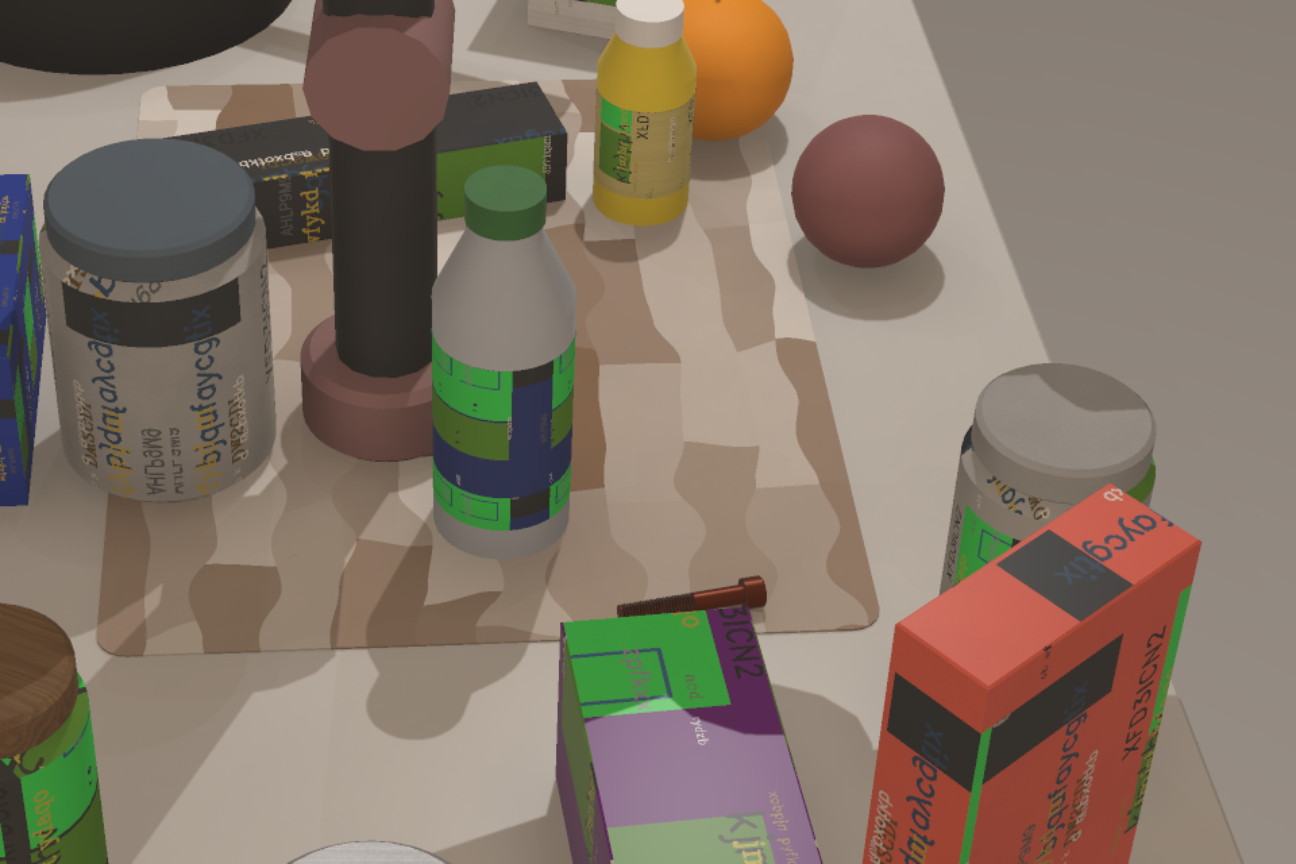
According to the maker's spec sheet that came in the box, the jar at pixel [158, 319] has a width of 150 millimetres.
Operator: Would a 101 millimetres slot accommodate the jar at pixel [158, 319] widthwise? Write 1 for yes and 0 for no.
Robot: 0
